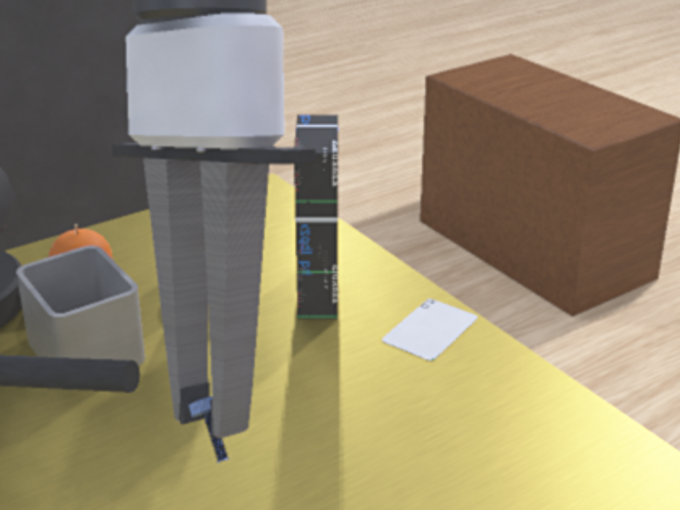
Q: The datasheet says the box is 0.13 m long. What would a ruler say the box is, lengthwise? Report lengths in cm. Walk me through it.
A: Actual span ≈ 13.0 cm (as stated)
Answer: 13.0 cm
